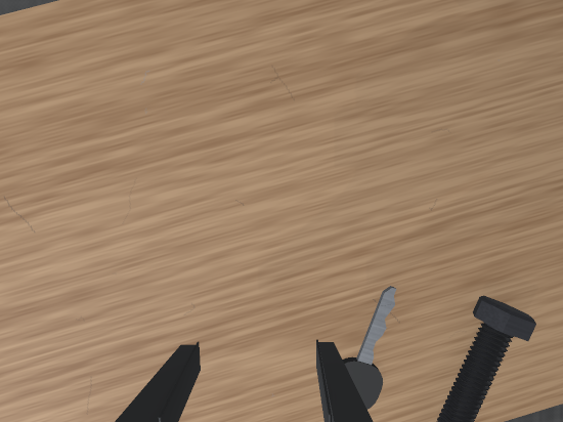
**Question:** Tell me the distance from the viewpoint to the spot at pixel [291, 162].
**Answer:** approximately 13.7 cm

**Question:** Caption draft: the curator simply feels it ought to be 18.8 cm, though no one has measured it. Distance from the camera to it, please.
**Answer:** approximately 13.7 cm

